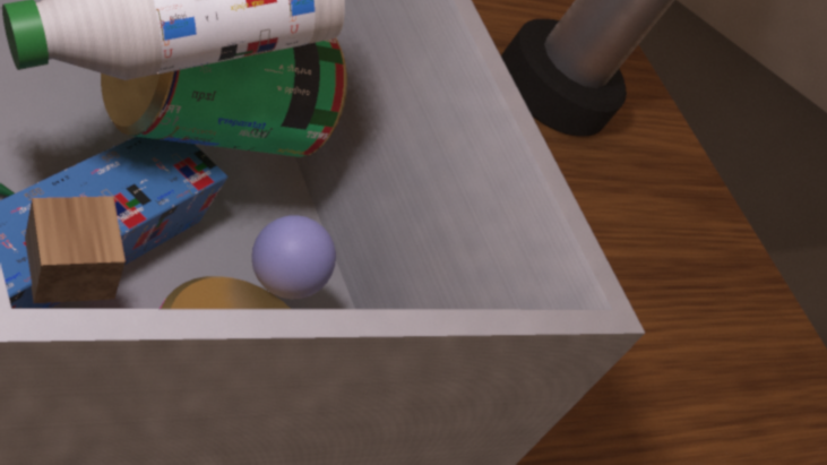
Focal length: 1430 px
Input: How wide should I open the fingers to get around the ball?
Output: around 4.2 centimeters
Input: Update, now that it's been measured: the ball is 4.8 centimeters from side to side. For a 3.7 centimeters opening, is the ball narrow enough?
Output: nope
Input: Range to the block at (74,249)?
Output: around 72.2 centimeters
